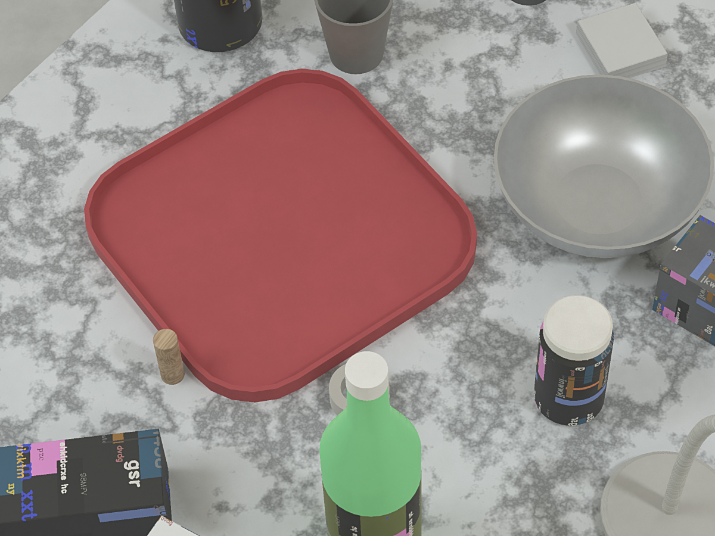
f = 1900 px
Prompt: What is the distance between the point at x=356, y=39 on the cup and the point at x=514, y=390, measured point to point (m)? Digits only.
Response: 0.38

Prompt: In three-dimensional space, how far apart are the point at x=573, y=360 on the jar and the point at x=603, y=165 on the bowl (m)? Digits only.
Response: 0.3

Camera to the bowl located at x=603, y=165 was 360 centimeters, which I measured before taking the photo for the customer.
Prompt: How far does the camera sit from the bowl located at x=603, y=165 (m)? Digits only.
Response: 3.6

